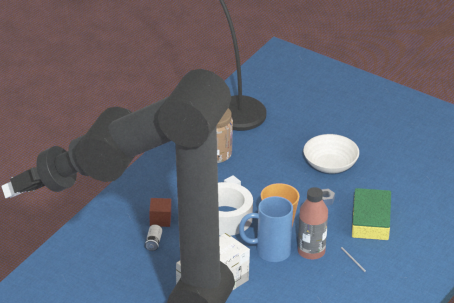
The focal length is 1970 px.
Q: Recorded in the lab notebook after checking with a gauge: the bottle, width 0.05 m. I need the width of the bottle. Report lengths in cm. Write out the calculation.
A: True size = 5.0 cm (given)
No estimate is needed, so the answer is 5.0 cm.
